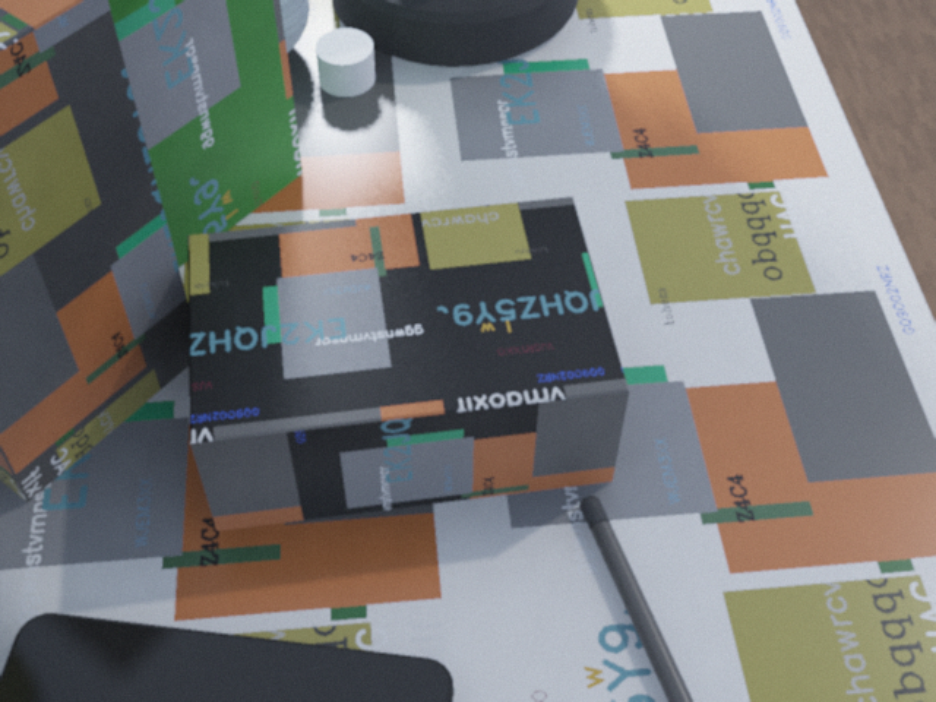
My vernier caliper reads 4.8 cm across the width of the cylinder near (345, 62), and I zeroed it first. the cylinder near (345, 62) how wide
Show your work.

Actual size = 4.8 cm (from the question)
So the width is 4.8 cm.
